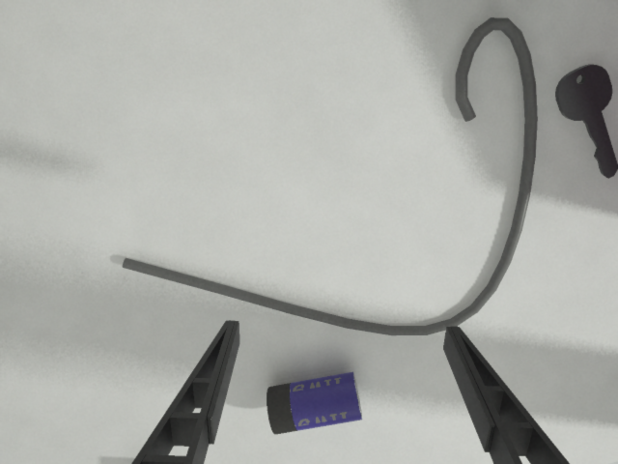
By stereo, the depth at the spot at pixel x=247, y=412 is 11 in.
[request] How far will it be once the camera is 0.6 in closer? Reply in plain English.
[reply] It works out to 10.4 in.
